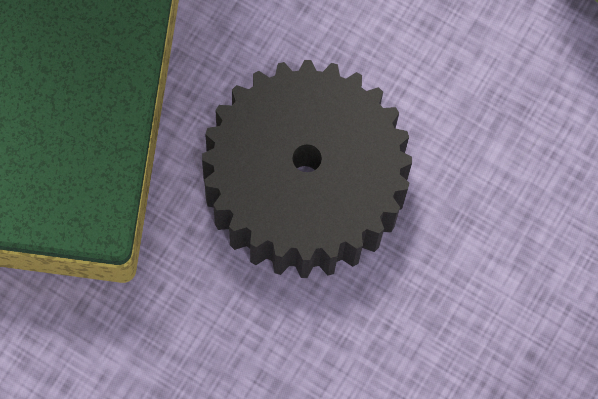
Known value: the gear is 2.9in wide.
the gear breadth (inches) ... 2.9
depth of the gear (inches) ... 25.5
